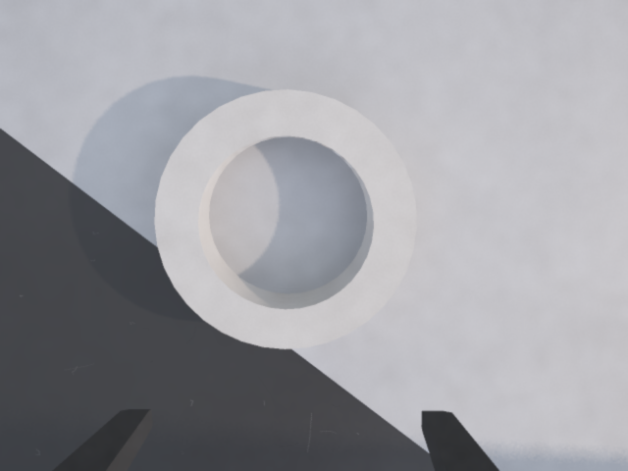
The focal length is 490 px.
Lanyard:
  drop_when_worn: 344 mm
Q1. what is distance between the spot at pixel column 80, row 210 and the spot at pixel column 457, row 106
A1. 185 mm

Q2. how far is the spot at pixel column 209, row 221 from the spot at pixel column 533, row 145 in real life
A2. 158 mm

